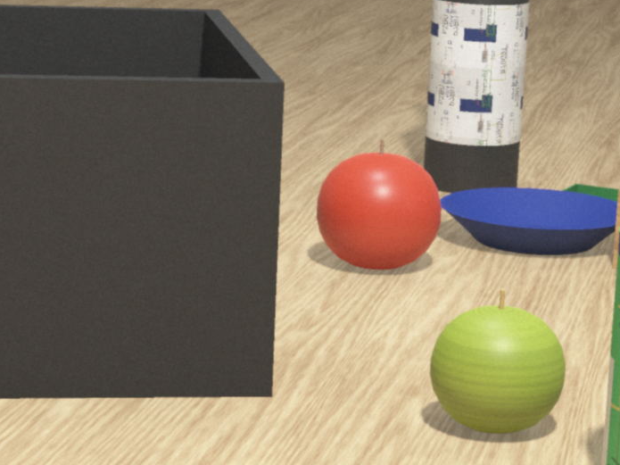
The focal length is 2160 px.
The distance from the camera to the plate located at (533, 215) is 1593 mm.
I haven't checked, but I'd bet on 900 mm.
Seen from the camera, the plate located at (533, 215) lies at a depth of 1593 mm.
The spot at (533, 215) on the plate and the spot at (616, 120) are 508 mm apart.
